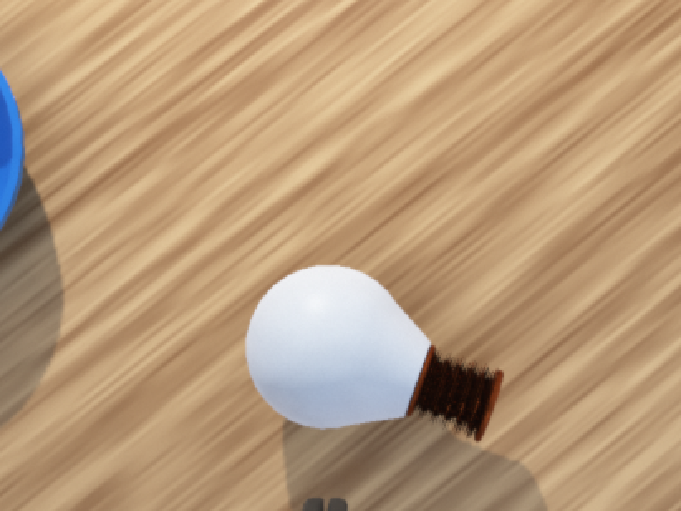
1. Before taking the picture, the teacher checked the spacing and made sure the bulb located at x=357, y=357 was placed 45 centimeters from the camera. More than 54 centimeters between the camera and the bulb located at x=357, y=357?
No
